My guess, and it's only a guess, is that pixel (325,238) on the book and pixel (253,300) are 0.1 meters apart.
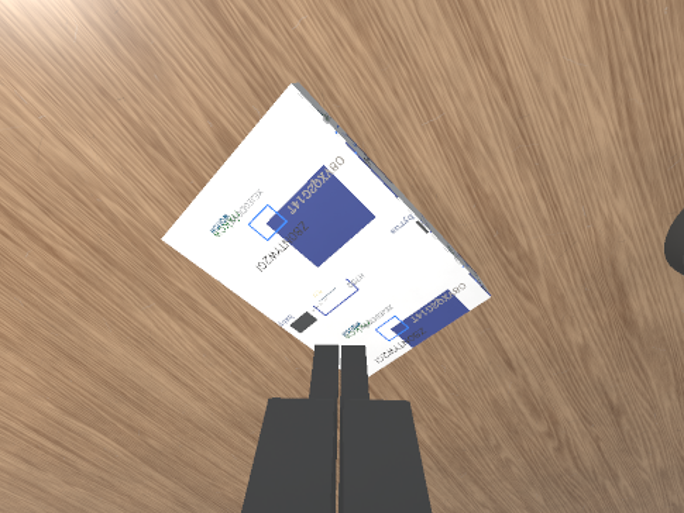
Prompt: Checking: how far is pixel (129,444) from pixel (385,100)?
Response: 0.48 meters.

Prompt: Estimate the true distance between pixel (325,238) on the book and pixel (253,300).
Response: 0.078 meters.

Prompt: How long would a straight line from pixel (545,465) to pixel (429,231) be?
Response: 0.386 meters.

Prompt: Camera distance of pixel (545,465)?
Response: 0.41 meters.

